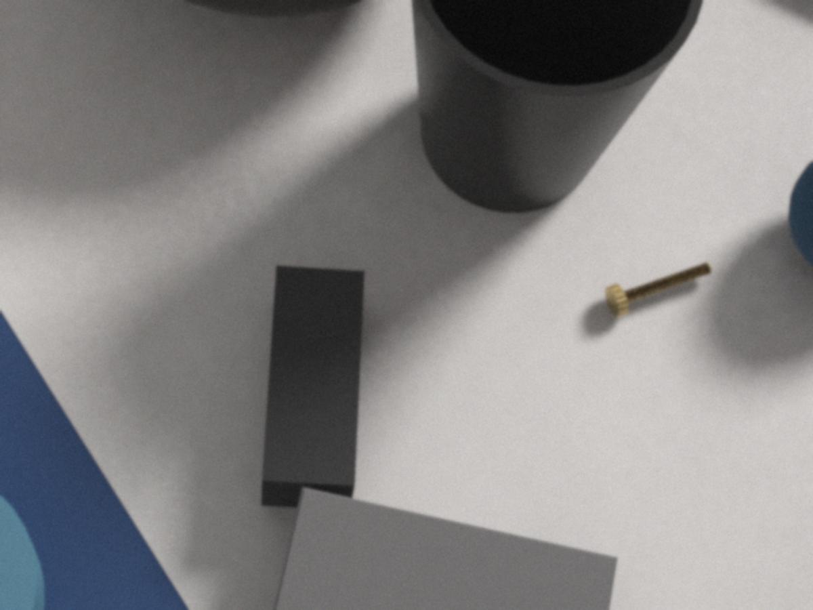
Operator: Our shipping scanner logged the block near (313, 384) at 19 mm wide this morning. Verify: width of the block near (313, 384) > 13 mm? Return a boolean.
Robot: true
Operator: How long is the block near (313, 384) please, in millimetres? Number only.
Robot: 49
